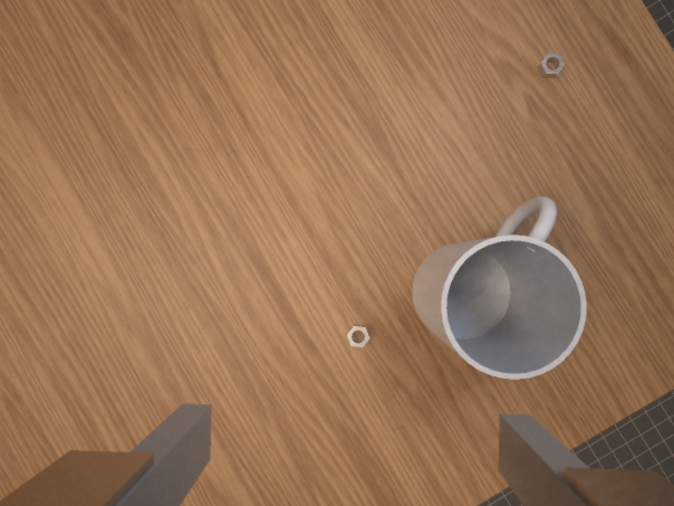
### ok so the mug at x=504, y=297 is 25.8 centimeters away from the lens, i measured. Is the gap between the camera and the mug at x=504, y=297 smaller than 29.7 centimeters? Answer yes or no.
yes

